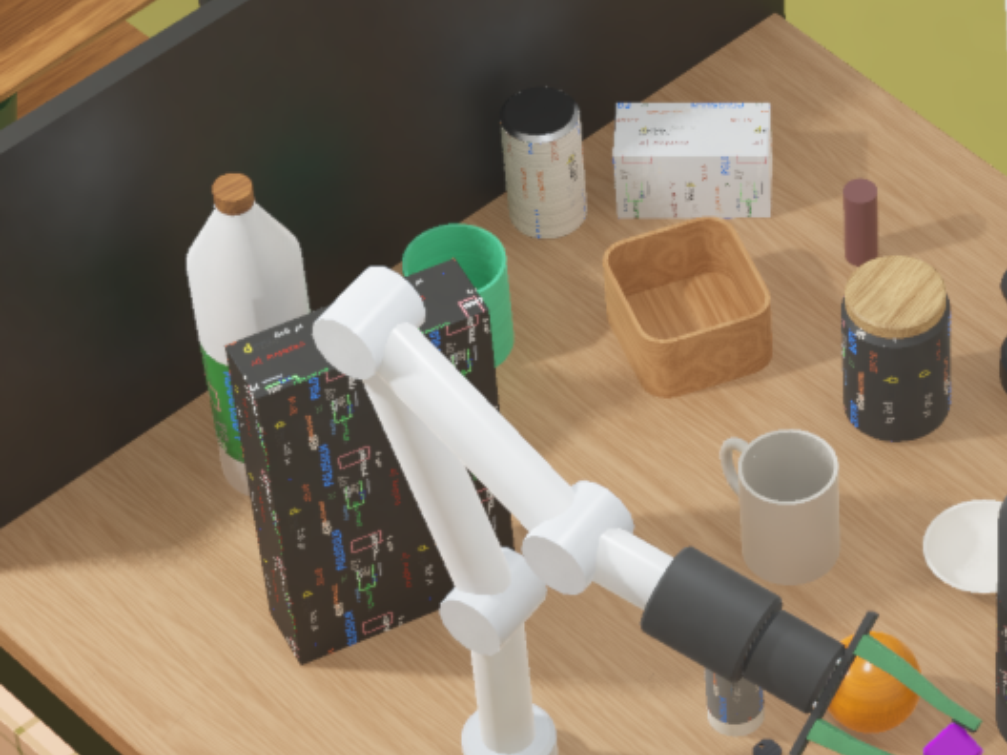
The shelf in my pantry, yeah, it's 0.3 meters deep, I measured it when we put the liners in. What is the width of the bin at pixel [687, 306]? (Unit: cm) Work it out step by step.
Distance from the camera ≈ 389.9 cm
Edge pixels: (613, 329), (764, 283)
Size in the image = √((764 − 613)² + (329 − 283)²) = 158 px
Focal length ≈ 4750 px
True size = distance from the camera × size in the image ÷ focal length = 389.9 × 158 ÷ 4750 = 13.0 cm
